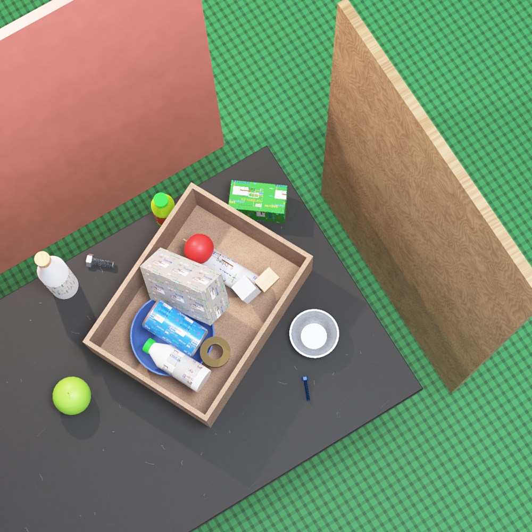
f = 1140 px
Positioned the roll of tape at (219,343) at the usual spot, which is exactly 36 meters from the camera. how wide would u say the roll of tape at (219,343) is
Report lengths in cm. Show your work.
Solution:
36 meters can't be right, so I'll go by the picture.
Depth ≈ 232.1 cm
Endpoints: (200, 352), (230, 352)
Size in the image = 230 - 200 = 30 px
Physical size = depth * size in the image / focal length = 232.1 * 30 / 1140 = 6.1 cm
